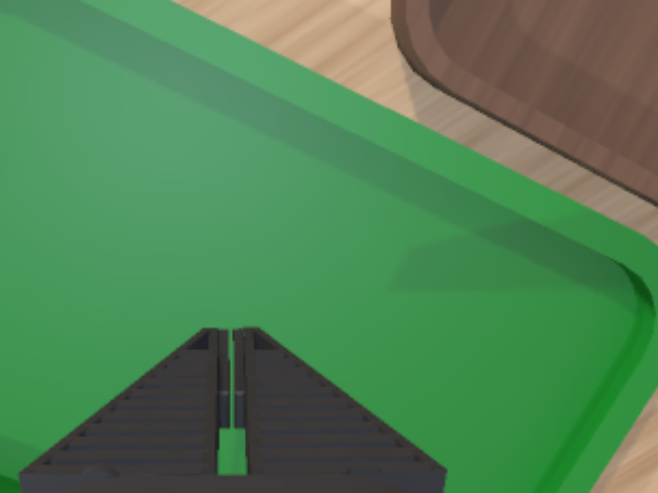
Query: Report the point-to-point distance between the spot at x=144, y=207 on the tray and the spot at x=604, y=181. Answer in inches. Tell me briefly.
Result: Roughly 4.1 inches.
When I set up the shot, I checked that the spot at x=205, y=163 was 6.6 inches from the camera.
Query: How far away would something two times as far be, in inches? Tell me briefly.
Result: That comes to 13.2 inches.
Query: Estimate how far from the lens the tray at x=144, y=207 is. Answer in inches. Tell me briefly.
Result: The camera is 6.6 inches from the tray at x=144, y=207.
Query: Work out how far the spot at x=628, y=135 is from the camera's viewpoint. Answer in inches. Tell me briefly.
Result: The camera is 7.3 inches from the spot at x=628, y=135.
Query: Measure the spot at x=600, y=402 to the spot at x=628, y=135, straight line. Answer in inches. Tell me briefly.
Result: Straight line: 2.5 inches.
